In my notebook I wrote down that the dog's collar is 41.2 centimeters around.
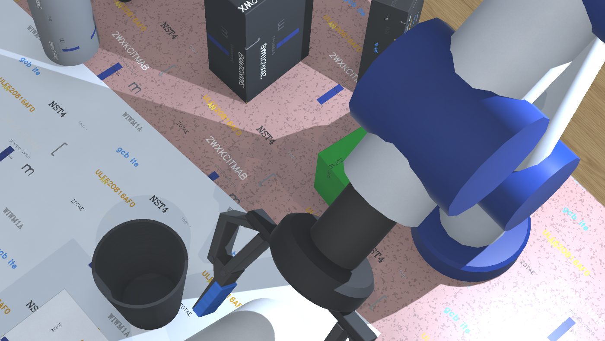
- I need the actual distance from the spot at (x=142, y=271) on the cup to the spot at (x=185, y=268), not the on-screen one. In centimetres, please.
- roughly 10.7 centimeters
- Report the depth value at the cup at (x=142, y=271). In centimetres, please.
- roughly 93.6 centimeters
